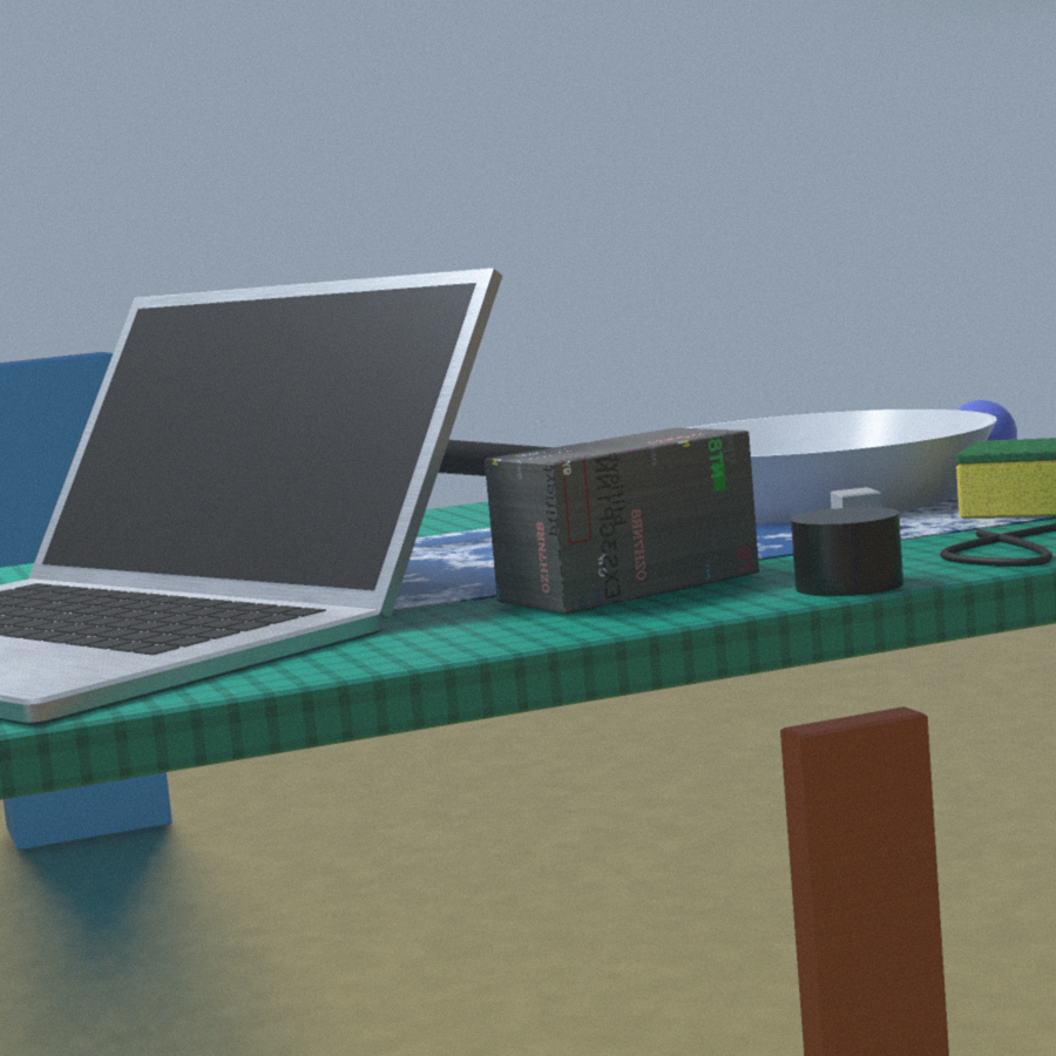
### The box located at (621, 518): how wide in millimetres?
I'd say 86 millimeters.

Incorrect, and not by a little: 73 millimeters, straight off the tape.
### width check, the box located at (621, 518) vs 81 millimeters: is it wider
no

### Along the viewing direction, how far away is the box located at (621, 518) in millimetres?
The camera is 893 millimeters from the box located at (621, 518).

